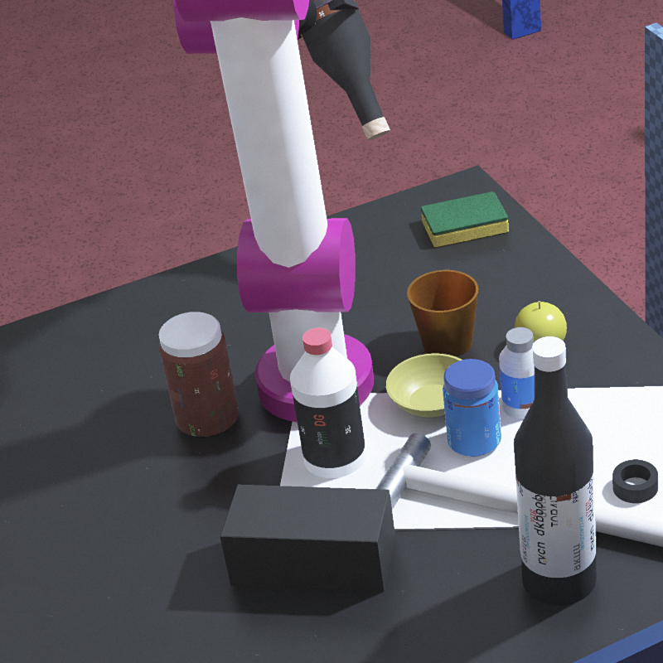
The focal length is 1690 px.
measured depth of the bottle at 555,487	159 centimetres
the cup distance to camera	196 centimetres
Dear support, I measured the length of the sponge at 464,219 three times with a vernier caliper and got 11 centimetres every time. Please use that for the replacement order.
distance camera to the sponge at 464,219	226 centimetres
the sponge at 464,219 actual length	11 centimetres
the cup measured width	8 centimetres
